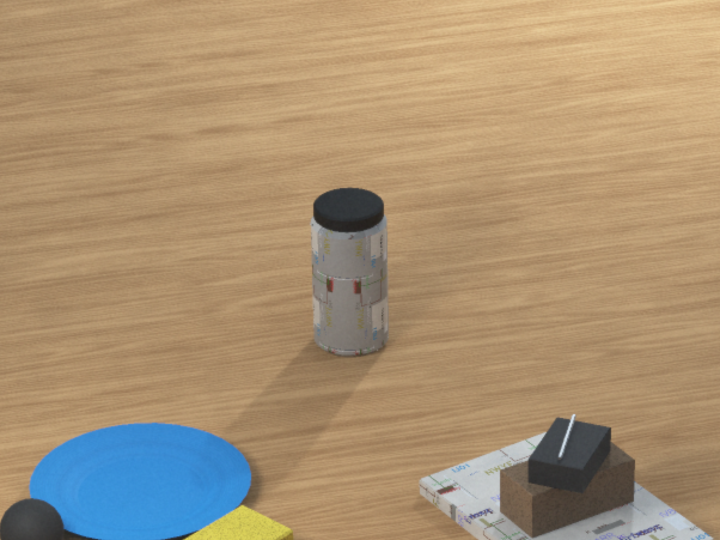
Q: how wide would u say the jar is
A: approximately 0.2 feet
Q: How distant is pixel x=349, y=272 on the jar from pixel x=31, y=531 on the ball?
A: approximately 1.5 feet
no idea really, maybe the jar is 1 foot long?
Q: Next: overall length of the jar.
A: approximately 0.5 feet
